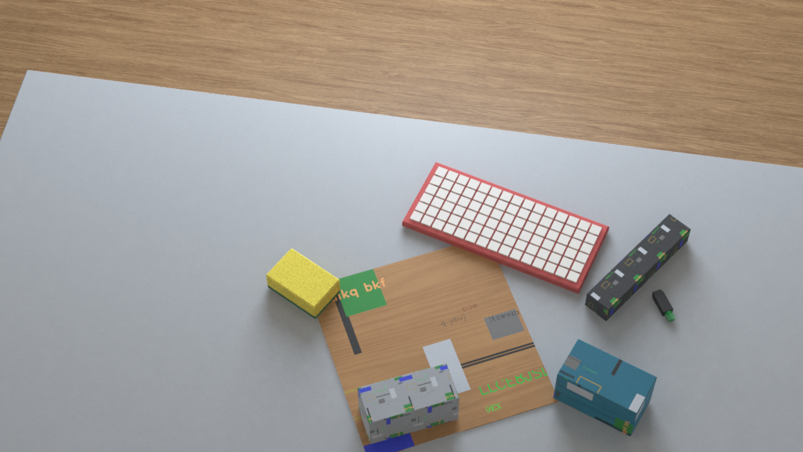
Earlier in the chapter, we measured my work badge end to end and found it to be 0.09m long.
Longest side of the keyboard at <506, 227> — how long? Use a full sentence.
The longest visible dimension of the keyboard at <506, 227> is 0.3m.
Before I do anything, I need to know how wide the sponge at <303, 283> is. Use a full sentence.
The sponge at <303, 283> measures 0.07m across.
